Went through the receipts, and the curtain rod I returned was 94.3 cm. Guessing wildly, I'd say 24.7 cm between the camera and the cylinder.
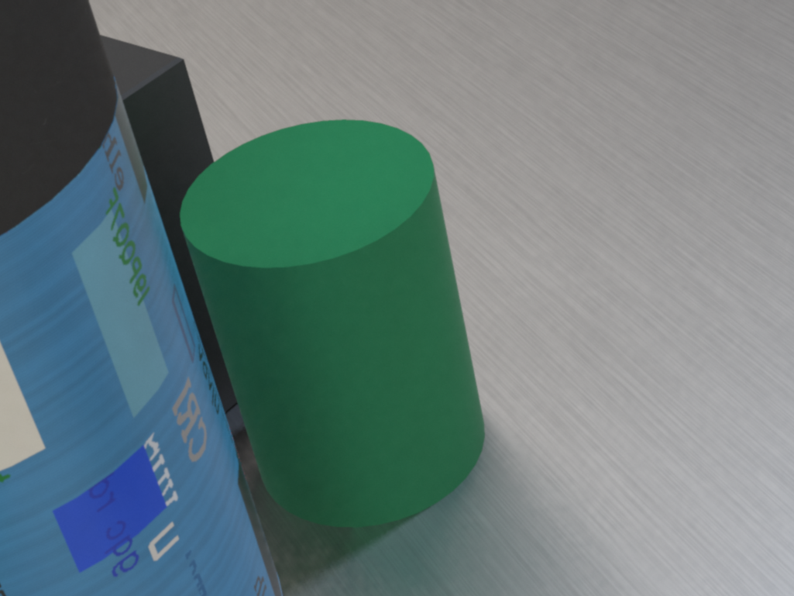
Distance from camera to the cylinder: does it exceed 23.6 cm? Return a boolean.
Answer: true
